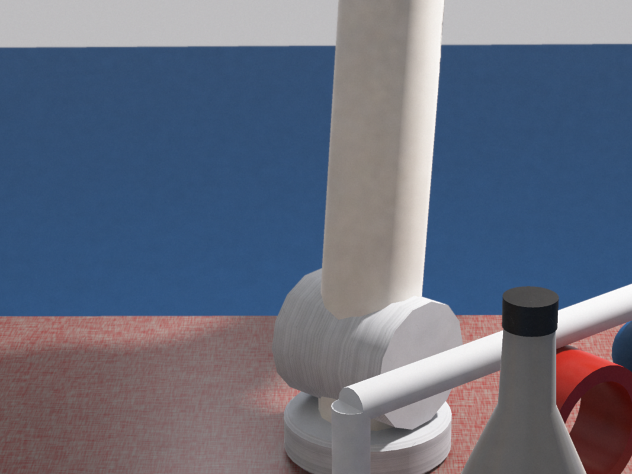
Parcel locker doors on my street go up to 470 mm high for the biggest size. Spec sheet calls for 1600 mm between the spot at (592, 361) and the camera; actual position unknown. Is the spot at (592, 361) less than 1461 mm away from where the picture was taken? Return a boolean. true
